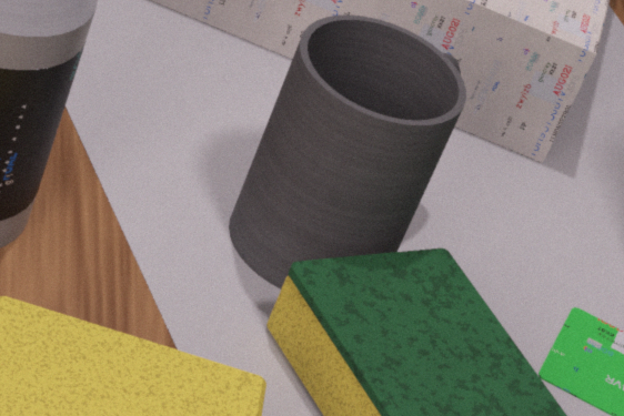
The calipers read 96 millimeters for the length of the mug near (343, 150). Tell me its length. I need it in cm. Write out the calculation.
Physical span: about 9.6 cm, as given
Answer: 9.6 cm
